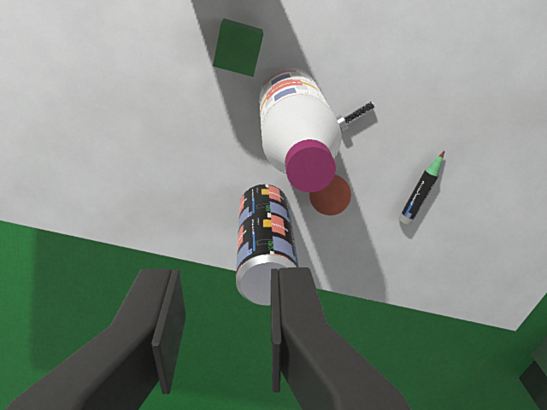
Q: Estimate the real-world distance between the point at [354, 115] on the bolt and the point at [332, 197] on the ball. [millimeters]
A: 82 millimeters.
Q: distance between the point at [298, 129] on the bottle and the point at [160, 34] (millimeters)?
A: 183 millimeters.
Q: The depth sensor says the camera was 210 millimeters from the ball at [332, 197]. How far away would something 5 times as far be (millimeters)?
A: 1050 millimeters.
